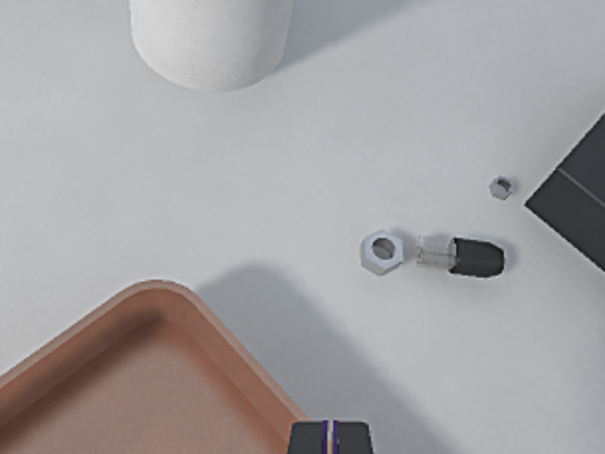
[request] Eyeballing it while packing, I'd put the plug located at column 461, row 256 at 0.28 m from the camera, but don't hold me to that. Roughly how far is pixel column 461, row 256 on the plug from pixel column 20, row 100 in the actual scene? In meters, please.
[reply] I'd say 0.197 m.
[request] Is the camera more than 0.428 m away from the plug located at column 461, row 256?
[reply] No
